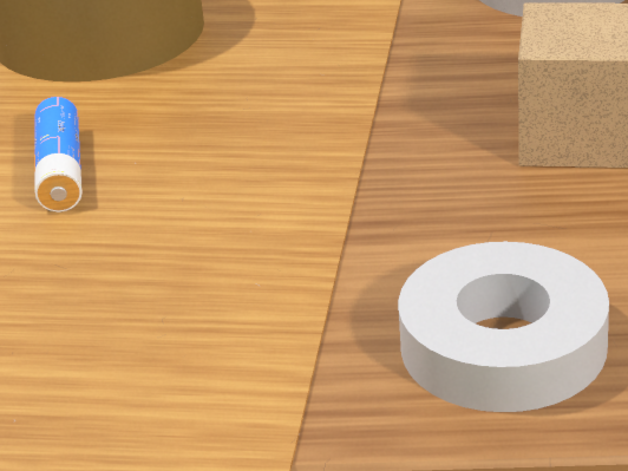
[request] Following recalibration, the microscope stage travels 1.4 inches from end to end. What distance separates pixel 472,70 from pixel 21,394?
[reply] 11 inches.
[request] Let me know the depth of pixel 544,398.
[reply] 20 inches.
